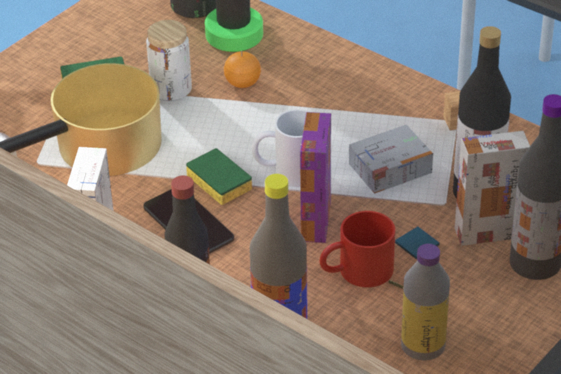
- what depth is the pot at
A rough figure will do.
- Around 267 cm
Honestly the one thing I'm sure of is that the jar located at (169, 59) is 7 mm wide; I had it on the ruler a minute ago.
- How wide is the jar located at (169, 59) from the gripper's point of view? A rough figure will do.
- It looks closer to 7 cm, so I'd double-check that 7 mm.
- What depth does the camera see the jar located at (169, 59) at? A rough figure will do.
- Around 263 cm
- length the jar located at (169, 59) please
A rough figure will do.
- Around 13 cm
